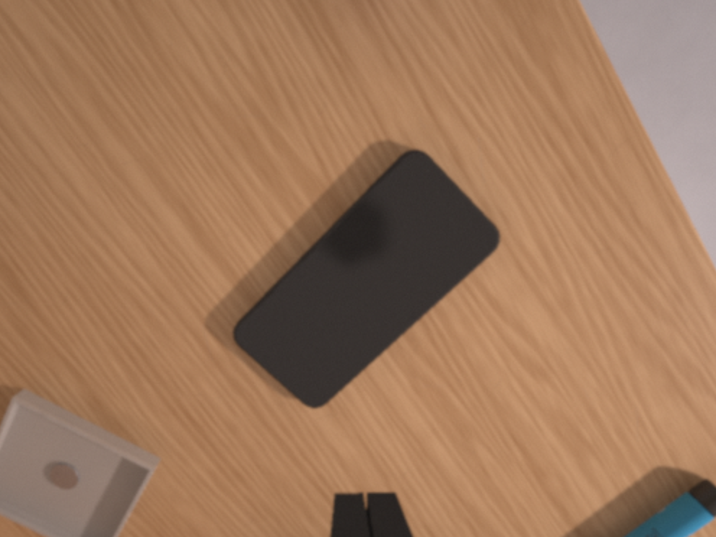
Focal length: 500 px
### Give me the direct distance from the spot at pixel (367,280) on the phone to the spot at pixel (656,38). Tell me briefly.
Around 102.7 cm, point to point.

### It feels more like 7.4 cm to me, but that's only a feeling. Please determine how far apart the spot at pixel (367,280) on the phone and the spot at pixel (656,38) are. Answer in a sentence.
That's roughly 102.7 cm.

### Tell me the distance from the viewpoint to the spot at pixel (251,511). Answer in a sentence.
Its depth is about 30.3 cm.

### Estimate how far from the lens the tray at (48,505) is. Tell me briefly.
Approximately 29.5 cm.

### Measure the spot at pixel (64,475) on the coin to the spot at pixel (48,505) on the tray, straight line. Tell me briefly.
2.9 cm

